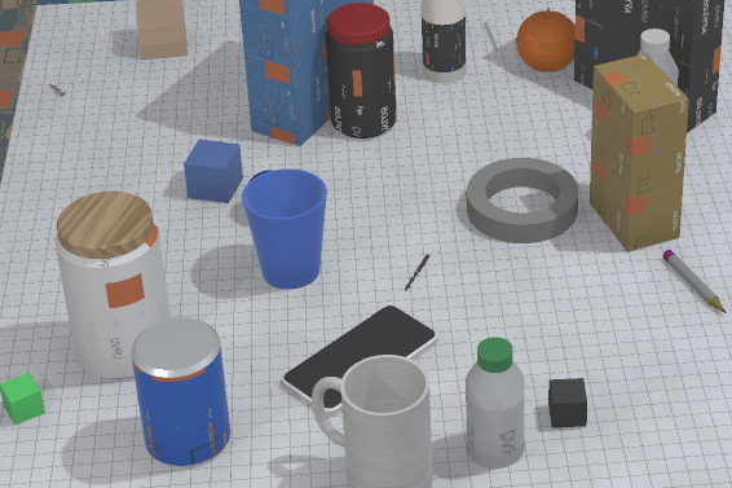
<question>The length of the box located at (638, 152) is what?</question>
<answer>About 0.19 m</answer>
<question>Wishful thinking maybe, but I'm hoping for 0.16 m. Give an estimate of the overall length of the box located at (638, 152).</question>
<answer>About 0.19 m</answer>
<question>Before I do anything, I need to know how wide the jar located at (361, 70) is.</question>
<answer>About 0.07 m</answer>
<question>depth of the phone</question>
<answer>About 1.66 m</answer>
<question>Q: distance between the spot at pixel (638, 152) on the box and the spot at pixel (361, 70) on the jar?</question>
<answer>About 0.34 m</answer>
